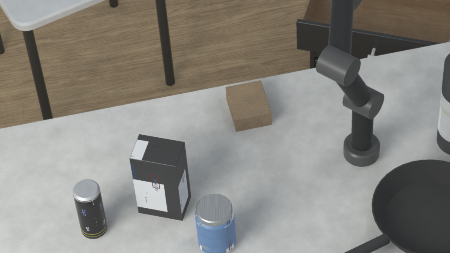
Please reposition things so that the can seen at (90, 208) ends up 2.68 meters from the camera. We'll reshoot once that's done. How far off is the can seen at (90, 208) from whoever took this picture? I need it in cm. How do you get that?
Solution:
Actual size: about 5.2 cm
Edge pixels: (76, 211), (103, 206)
Apparent size = sqrt((103 - 76)^2 + (211 - 206)^2) = 27 px
Focal length: about 1370 px
Depth = focal length * actual size / apparent size = 1370 * 5.2 / 27 = 263.9 cm
